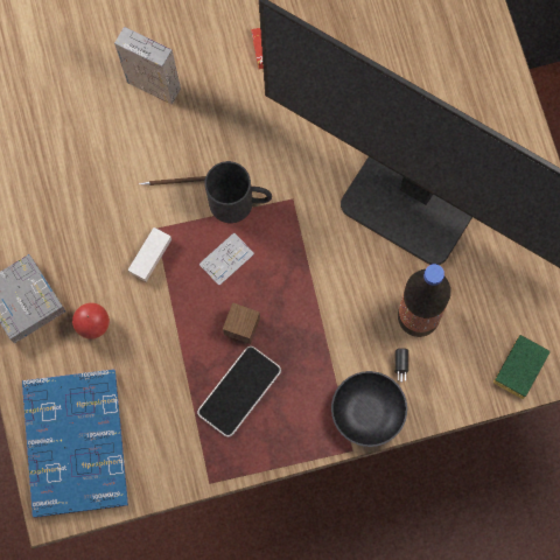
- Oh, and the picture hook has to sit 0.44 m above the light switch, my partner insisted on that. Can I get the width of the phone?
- 0.07 m
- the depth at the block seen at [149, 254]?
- 2.46 m
